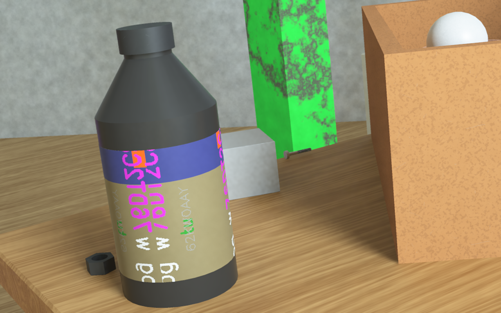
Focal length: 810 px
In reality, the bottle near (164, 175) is 65 mm wide.
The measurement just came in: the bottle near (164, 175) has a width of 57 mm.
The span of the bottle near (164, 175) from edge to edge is 57 mm.
